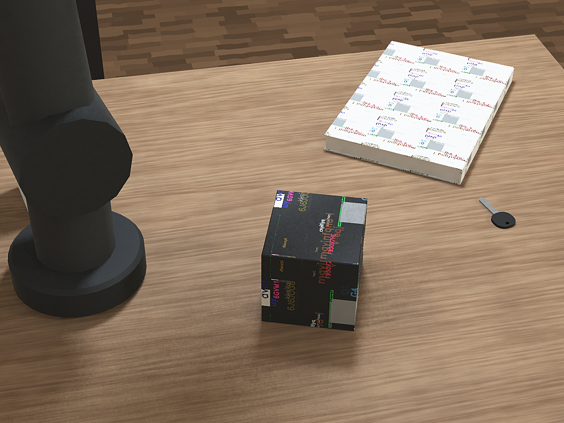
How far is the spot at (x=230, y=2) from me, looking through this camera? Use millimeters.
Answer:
roughly 3245 mm
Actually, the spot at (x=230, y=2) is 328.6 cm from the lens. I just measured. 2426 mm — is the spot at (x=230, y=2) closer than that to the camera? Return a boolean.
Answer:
false
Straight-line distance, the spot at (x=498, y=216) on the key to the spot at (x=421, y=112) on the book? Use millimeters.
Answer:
roughly 185 mm
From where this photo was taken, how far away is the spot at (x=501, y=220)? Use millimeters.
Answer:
roughly 1058 mm
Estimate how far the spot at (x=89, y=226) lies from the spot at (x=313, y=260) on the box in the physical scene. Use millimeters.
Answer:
roughly 207 mm
